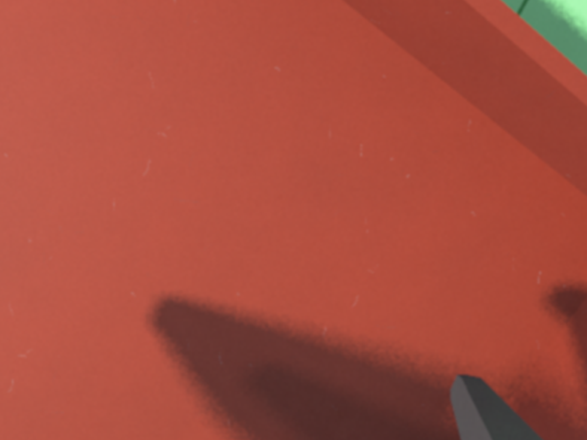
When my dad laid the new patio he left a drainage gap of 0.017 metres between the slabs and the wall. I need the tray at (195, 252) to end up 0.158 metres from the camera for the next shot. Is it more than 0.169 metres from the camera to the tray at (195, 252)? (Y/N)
N.
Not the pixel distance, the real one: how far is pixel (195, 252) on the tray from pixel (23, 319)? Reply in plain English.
Looks like 0.045 metres.
